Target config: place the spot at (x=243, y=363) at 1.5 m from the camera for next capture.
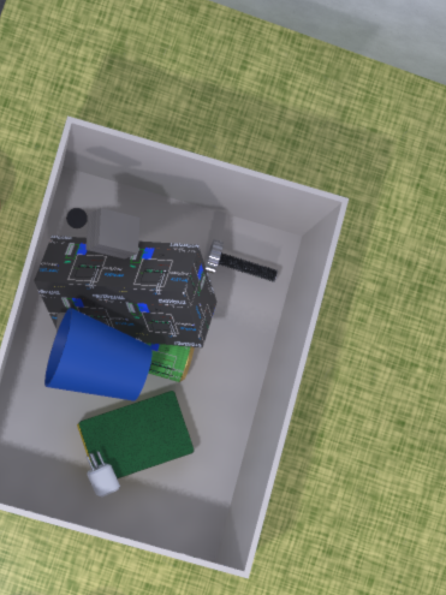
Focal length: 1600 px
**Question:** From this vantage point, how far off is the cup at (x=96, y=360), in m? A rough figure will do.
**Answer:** 1.6 m.

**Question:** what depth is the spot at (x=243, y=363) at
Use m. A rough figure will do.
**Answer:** 1.8 m.

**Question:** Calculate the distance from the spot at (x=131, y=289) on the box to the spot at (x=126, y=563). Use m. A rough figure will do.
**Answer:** 0.3 m.

